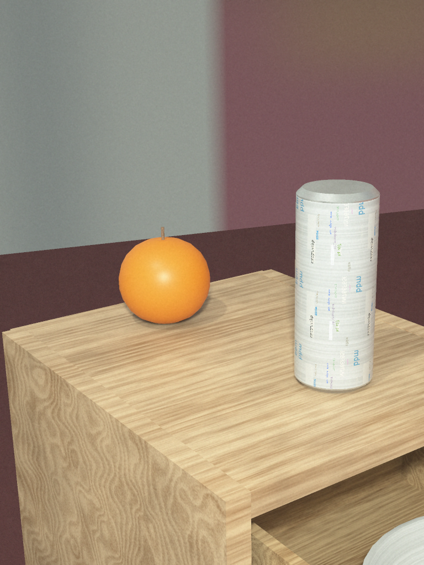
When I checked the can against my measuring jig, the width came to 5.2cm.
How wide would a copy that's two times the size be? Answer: 10.4cm
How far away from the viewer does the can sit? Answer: approximately 55.4cm
